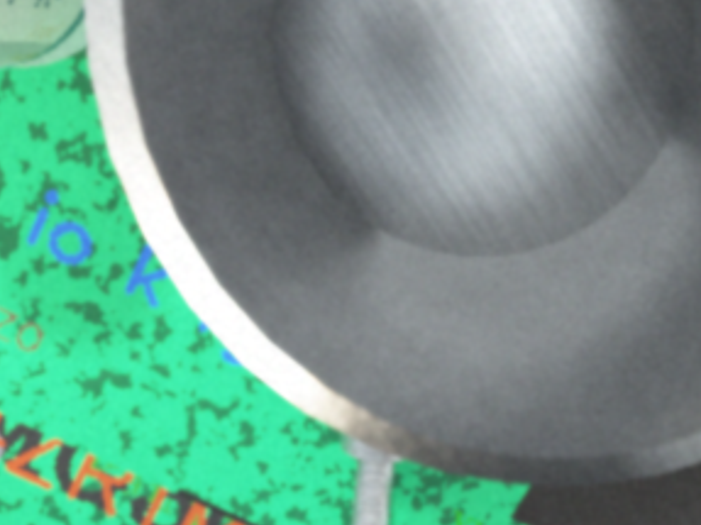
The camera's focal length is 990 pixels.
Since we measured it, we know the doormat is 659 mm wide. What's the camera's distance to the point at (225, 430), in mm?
209
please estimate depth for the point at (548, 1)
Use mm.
185
